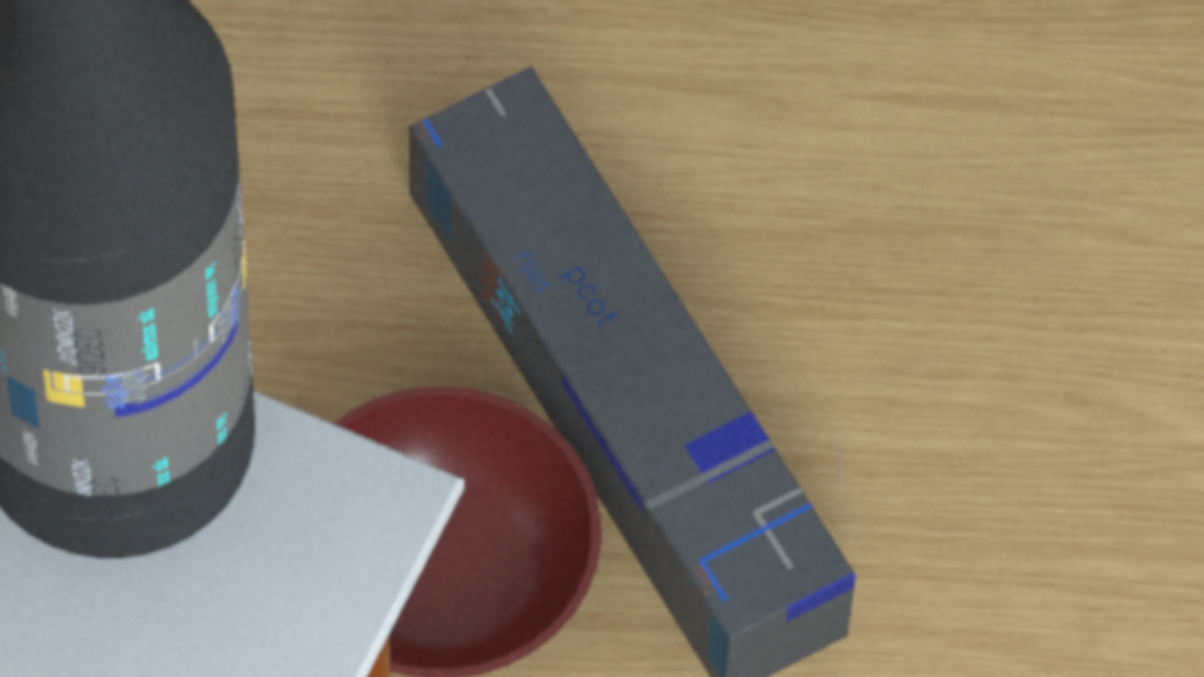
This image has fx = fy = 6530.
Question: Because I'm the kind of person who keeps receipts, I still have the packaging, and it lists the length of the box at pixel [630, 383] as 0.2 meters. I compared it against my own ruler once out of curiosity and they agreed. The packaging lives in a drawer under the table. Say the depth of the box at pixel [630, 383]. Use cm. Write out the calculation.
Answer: Real size = 20.0 cm (your figure)
Edge pixels: (457, 102), (802, 658)
Size in the image = √((802 - 457)² + (658 - 102)²) = 654 px
Distance = focal length · real size / size in the image = 6530 · 20.0 / 654 = 199.7 cm
